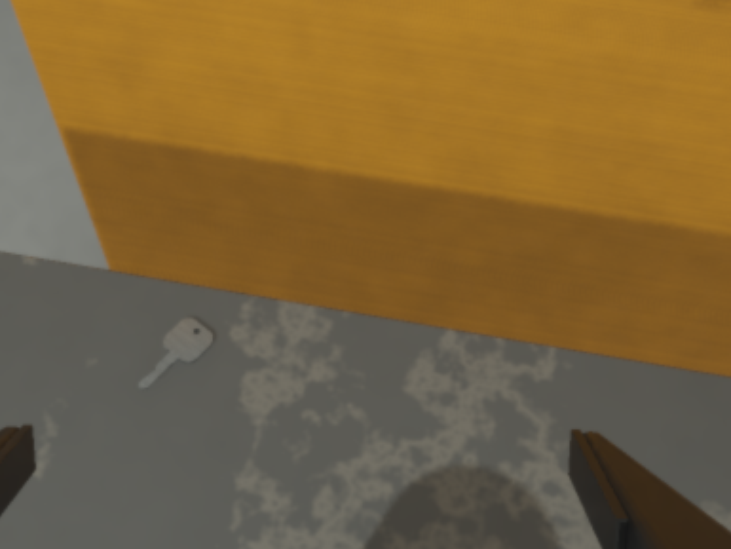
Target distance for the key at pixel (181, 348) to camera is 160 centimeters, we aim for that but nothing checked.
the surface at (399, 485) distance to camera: 52 centimeters
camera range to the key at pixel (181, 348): 55 centimeters
